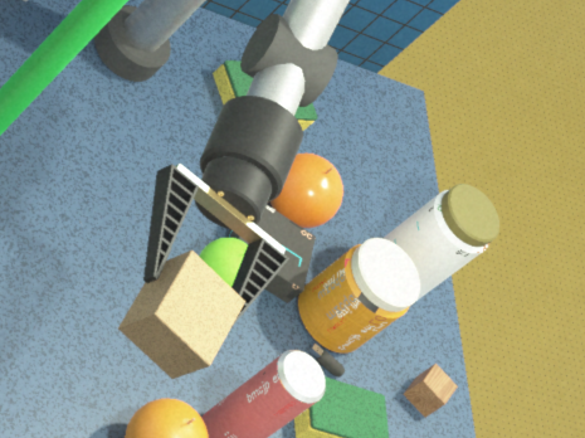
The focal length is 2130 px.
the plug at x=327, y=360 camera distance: 212 cm
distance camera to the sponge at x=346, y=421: 206 cm
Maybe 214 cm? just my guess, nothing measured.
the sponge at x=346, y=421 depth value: 206 cm
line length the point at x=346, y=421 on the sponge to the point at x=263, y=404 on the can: 17 cm
